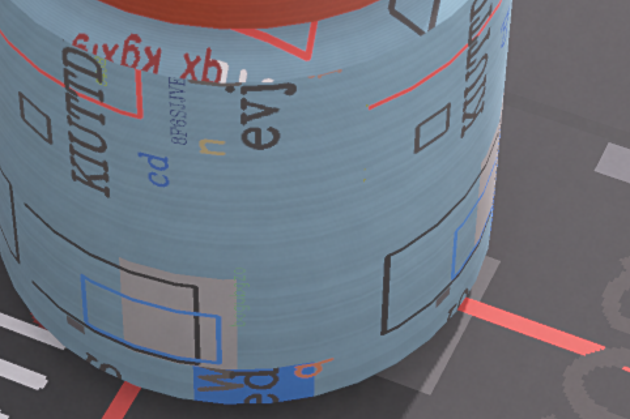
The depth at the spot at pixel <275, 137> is 39.9 centimeters.
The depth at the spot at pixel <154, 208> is 41.3 centimeters.
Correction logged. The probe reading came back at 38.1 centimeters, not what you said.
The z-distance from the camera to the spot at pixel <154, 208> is 38.1 centimeters.
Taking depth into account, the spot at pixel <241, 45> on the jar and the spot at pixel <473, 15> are 3.2 centimeters apart.
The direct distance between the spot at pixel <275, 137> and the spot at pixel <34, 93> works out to 3.3 centimeters.
